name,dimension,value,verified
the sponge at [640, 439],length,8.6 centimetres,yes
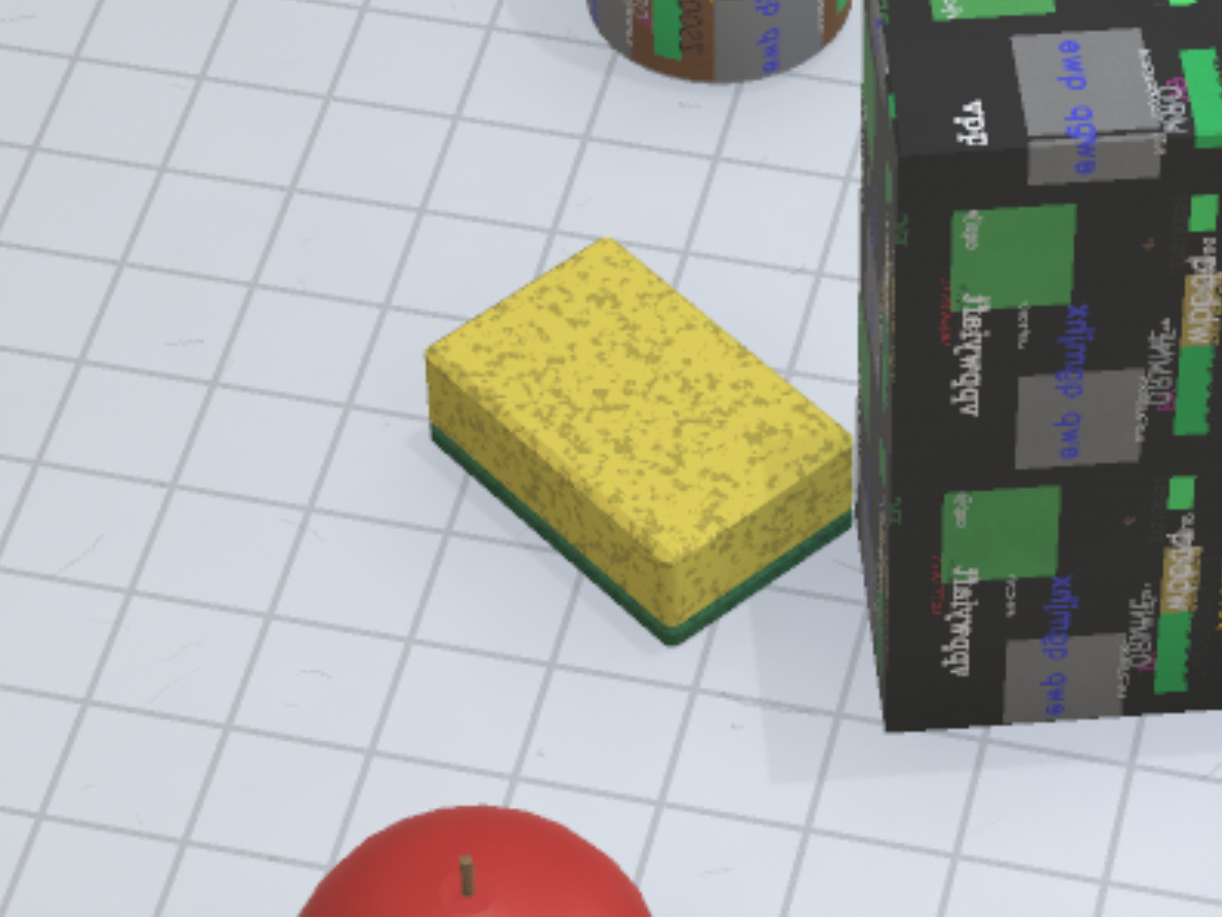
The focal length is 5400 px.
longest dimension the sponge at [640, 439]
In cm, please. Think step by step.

Actual size = 8.6 cm (as stated)
Answer: 8.6 cm
